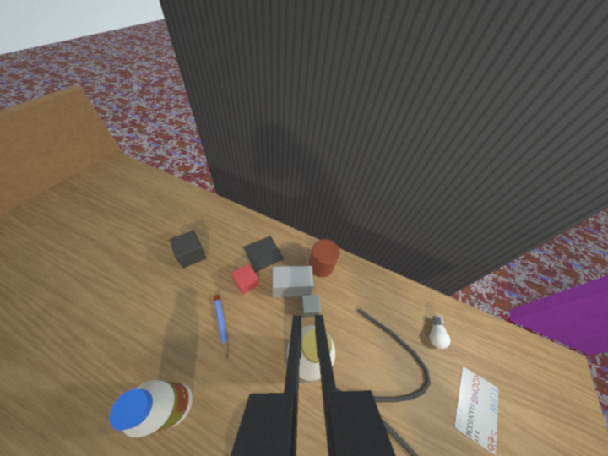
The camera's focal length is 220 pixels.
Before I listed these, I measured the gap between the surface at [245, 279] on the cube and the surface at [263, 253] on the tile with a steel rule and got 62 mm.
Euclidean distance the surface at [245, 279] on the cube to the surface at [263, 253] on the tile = 62 mm
